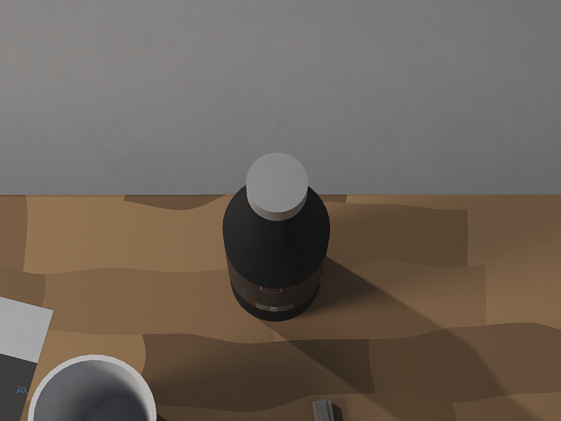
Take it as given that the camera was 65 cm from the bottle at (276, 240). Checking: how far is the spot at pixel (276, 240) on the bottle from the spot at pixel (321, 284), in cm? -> 17.9
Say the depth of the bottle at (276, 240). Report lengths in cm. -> 65
